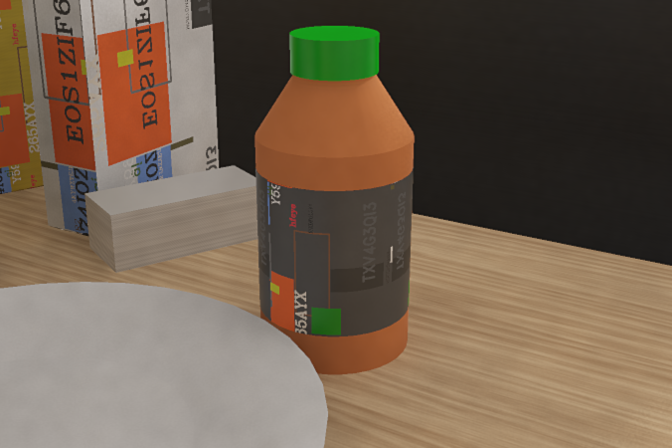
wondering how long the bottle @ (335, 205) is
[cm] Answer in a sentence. The overall length of the bottle @ (335, 205) works out to 12cm.
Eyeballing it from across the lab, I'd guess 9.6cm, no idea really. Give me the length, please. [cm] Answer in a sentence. The span of the bottle @ (335, 205) along its longest direction is 12cm.
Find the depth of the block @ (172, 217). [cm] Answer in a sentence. The block @ (172, 217) sits 41cm from the camera.
